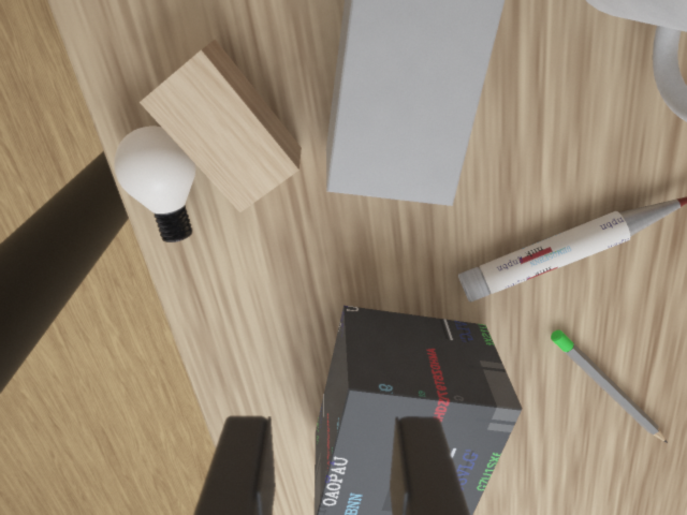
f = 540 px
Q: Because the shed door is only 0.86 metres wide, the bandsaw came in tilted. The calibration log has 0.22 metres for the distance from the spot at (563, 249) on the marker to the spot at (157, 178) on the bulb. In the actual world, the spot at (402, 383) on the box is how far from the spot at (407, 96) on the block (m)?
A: about 0.147 metres
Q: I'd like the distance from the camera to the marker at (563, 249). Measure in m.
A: about 0.307 metres
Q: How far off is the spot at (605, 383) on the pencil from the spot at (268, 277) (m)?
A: about 0.238 metres
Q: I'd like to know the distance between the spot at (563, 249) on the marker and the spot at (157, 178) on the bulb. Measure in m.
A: 0.22 metres
